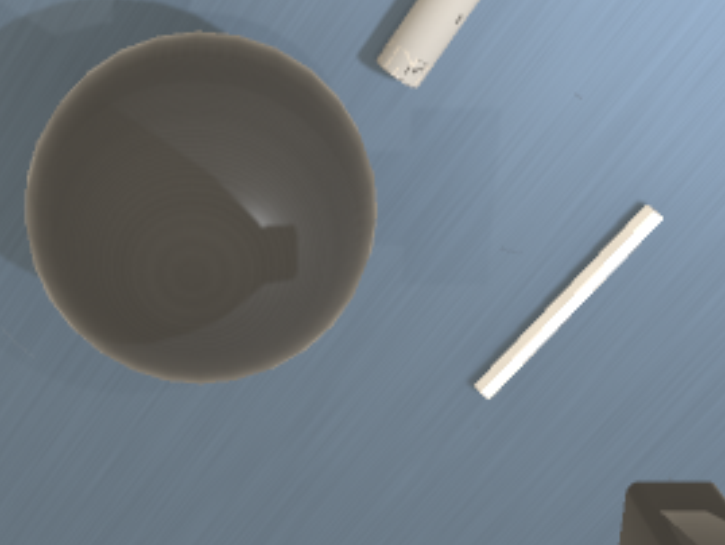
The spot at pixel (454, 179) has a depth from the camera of 24.2 cm.
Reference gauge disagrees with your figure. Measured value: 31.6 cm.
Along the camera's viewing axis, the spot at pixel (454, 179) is 31.6 cm out.
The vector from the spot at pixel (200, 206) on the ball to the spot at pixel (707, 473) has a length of 21.4 cm.
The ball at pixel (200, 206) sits 22.3 cm from the camera.
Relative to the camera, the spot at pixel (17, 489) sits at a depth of 34.3 cm.
